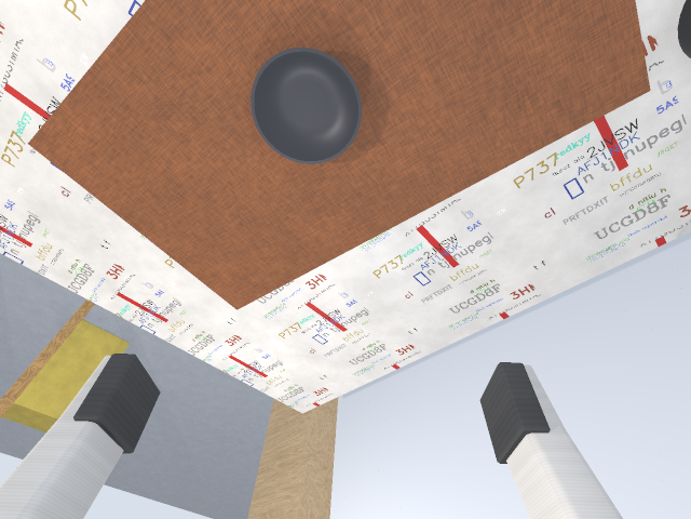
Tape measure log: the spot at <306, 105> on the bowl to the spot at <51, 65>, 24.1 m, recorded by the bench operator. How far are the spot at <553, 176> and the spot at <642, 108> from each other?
9 cm
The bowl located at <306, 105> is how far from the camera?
33.7 cm
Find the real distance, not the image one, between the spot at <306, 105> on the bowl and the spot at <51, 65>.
I think there's been a mix-up: it looks like 24.1 cm, not 24.1 m.
